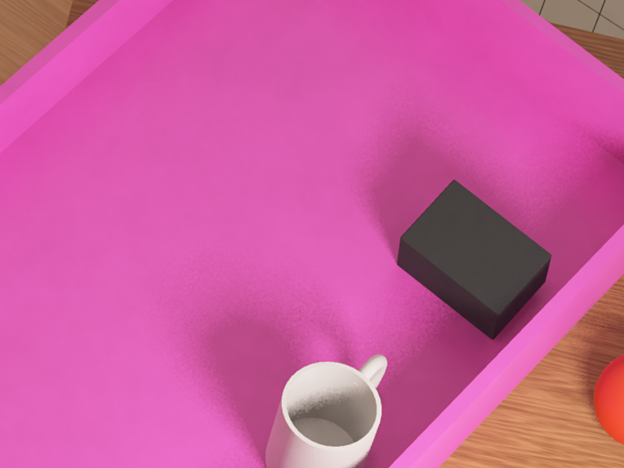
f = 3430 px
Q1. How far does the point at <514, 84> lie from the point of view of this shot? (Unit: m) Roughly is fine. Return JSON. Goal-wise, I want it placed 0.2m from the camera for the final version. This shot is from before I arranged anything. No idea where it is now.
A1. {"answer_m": 2.6}

